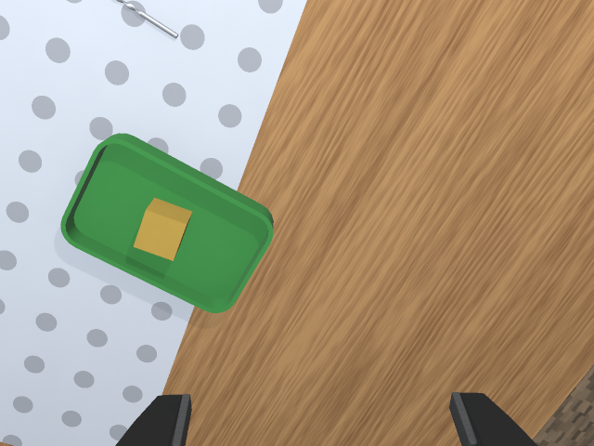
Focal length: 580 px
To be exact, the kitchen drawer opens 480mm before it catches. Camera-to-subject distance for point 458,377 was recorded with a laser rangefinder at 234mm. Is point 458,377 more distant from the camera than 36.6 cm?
no
